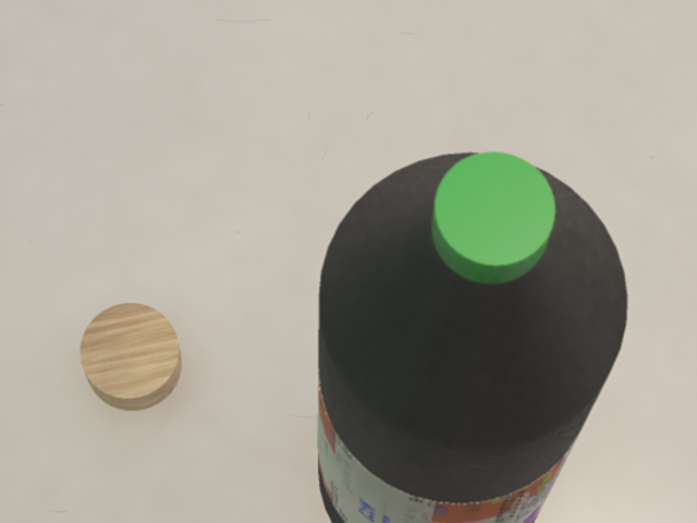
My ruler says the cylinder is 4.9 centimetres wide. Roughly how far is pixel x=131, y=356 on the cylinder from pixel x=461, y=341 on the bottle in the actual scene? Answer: about 36.9 centimetres
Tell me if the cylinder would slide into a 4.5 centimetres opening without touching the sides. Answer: nope
